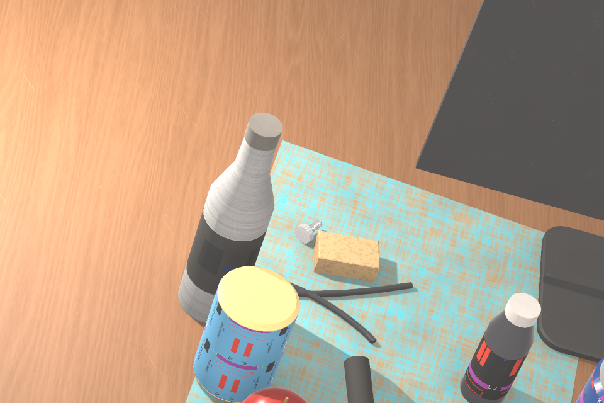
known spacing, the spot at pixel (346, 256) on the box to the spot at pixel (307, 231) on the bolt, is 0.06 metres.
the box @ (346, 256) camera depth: 2.38 metres.
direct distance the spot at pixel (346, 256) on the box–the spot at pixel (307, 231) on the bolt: 0.06 metres.
